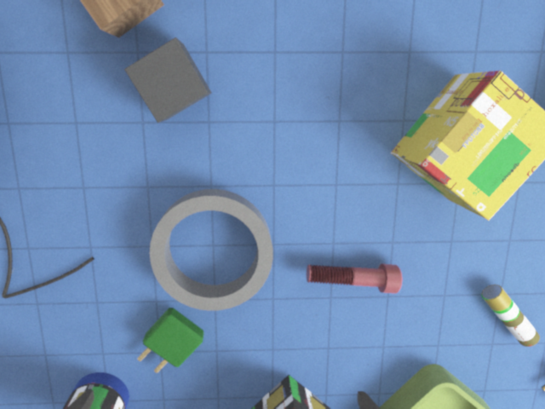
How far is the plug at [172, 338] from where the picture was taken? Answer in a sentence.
The camera is separated from the plug at [172, 338] by 0.352 m.
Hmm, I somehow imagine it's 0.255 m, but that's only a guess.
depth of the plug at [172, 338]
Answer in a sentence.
The distance between the lens and the plug at [172, 338] is 0.352 m.
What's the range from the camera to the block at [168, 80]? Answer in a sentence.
Measured from the camera, the block at [168, 80] is 0.275 m away.
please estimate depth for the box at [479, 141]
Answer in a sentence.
In camera coordinates, the box at [479, 141] has a depth of 0.283 m.
